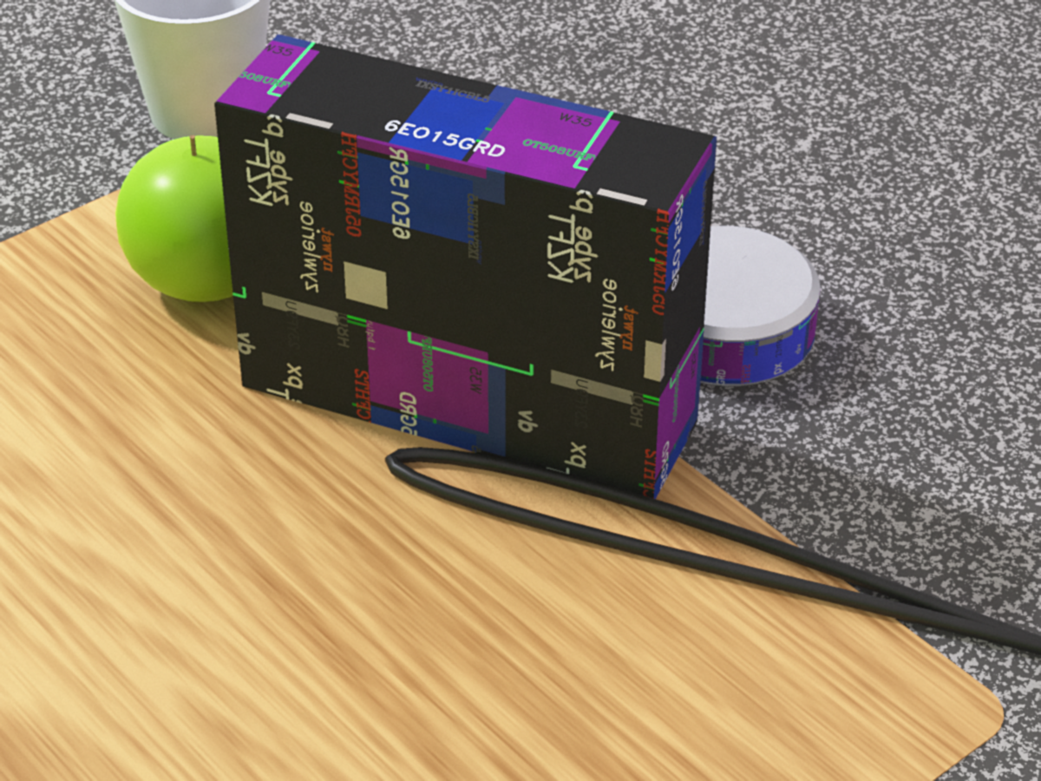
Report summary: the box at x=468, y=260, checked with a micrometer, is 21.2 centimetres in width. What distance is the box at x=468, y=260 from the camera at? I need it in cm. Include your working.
Physical span ≈ 21.2 cm, as given
Opposite edges: (225, 210), (703, 321)
Apparent span = √((703 - 225)² + (321 - 210)²) = 491 px
Focal length ≈ 2360 px
Distance = focal length × physical span / apparent span = 2360 × 21.2 / 491 = 101.9 cm
